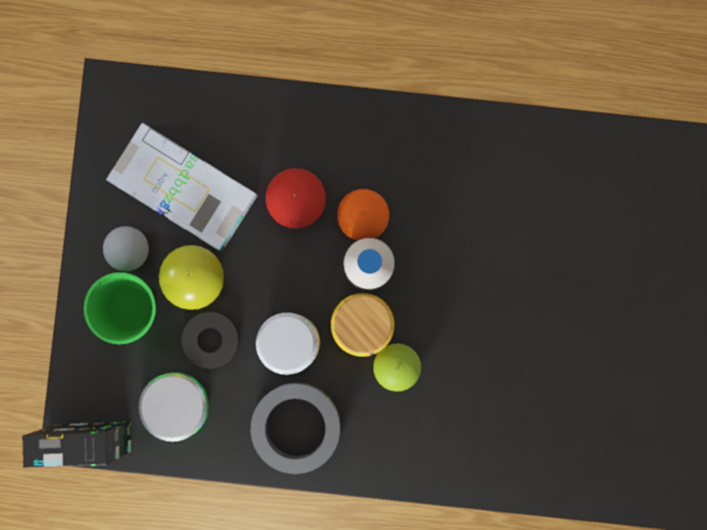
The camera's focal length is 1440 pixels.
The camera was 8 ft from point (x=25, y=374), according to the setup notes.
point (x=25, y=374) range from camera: 8 ft.
